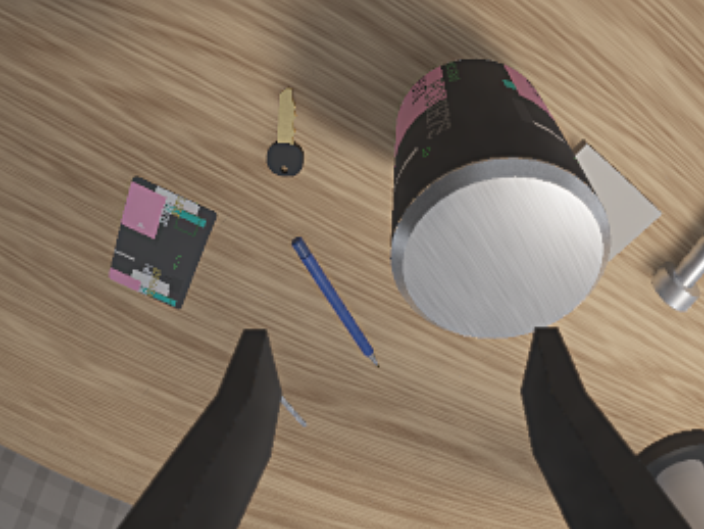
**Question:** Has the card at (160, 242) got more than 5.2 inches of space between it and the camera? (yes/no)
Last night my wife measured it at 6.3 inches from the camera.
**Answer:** yes

